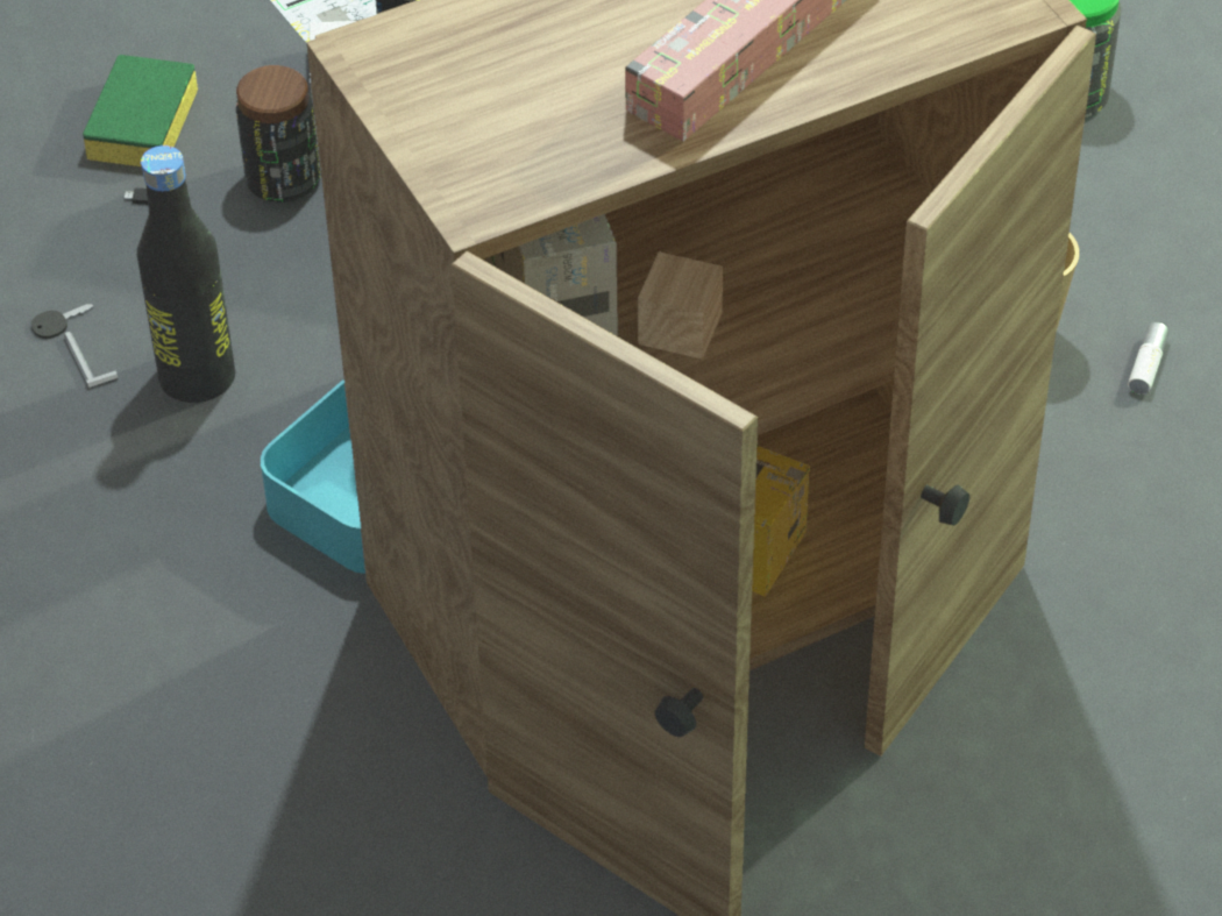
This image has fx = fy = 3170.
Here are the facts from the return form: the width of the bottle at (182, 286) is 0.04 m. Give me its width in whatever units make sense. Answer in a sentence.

It's 0.04 m.

